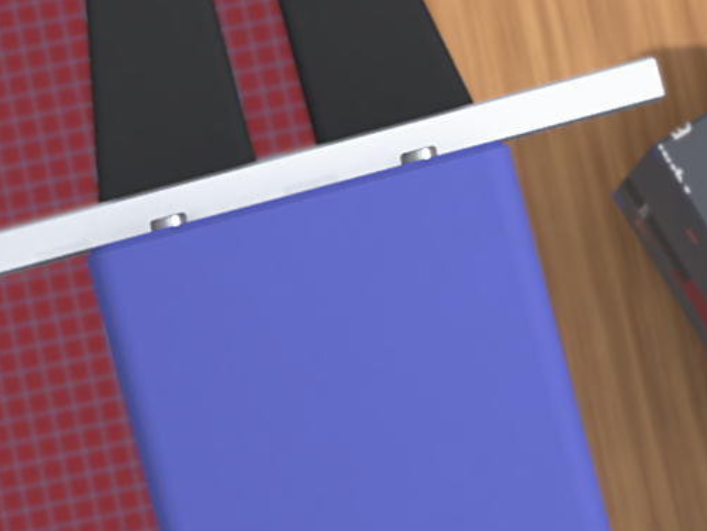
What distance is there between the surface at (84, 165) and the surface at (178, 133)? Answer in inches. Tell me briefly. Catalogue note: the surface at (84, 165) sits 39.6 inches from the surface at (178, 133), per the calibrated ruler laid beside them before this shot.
39.6 inches
